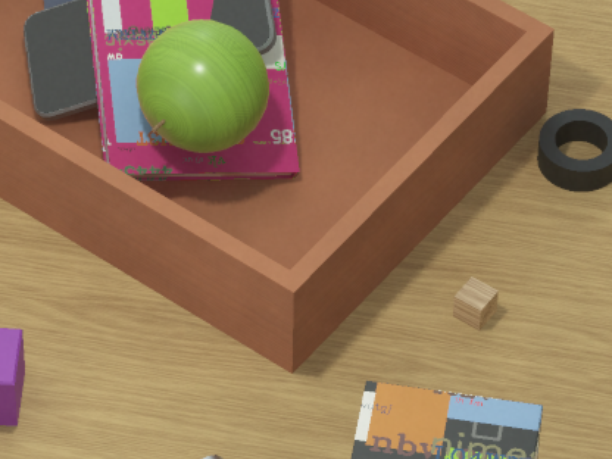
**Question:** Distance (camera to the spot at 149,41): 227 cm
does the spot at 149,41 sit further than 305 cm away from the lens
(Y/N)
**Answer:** N.

